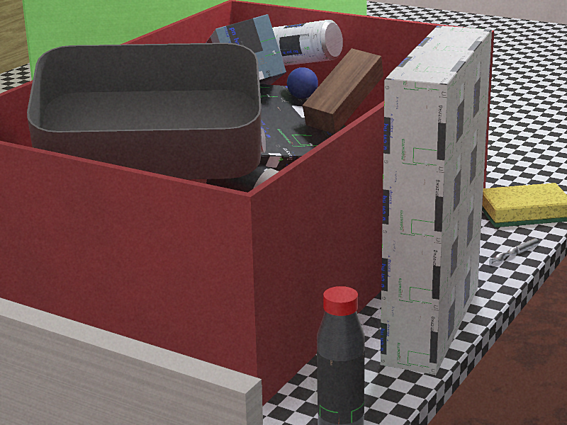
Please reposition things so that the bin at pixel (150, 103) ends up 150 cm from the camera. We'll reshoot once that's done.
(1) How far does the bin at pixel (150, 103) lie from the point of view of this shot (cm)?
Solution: 128.5 cm.
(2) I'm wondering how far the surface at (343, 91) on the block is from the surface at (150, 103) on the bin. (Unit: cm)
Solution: 24.6 cm.
